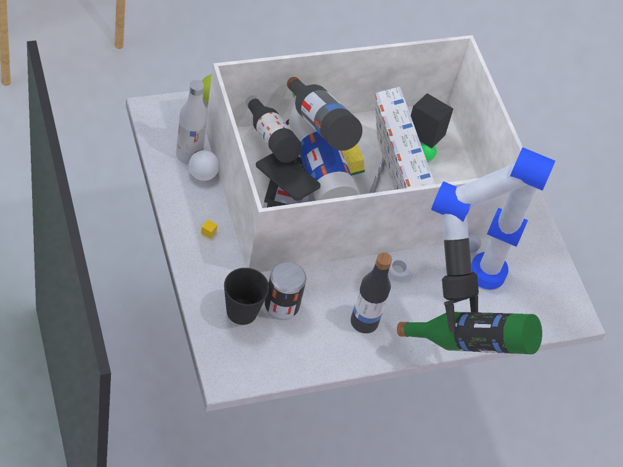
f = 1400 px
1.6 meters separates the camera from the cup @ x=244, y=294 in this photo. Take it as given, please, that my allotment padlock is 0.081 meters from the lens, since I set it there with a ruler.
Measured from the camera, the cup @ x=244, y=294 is 1.6 meters away.
